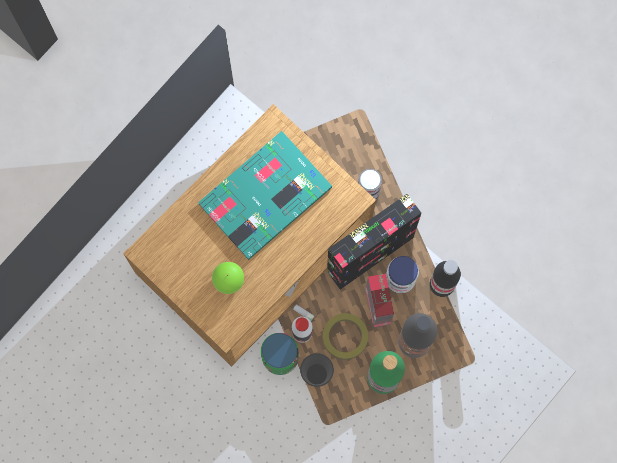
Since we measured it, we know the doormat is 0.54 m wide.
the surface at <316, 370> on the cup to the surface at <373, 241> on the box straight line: 0.39 m
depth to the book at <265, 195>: 3.55 m
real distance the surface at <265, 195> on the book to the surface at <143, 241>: 0.28 m
